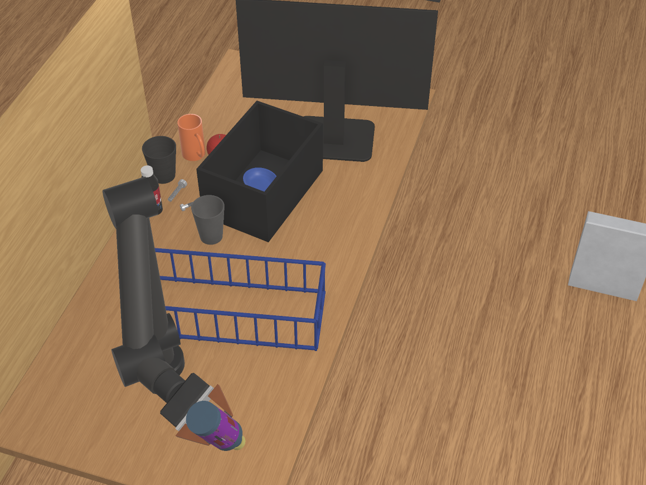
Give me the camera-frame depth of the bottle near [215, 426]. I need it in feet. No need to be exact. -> Roughly 5 ft.
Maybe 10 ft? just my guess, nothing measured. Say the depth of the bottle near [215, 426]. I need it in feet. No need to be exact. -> It's about 5 ft away.
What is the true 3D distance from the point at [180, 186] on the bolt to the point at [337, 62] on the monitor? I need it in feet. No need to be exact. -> 2 ft
